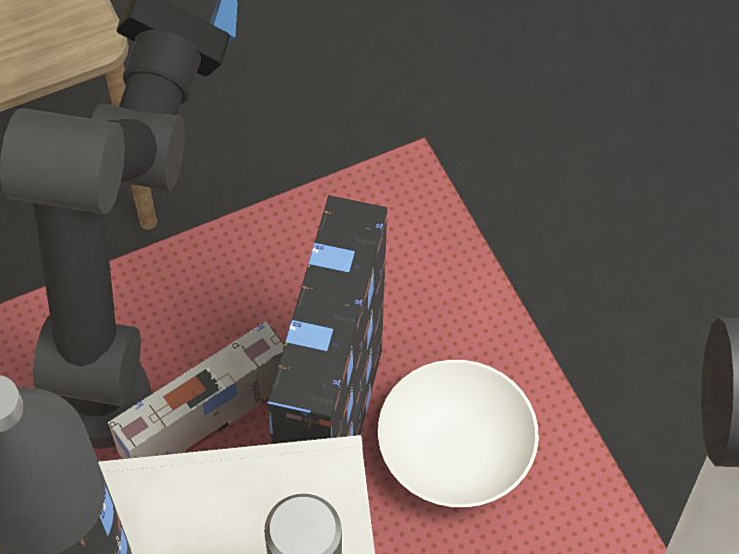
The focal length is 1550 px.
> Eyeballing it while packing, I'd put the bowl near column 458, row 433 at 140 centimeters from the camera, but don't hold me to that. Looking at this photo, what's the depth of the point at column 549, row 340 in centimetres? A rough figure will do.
244
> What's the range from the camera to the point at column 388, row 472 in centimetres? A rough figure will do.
153
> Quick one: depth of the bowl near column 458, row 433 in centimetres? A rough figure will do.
155
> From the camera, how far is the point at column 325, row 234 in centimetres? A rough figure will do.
134
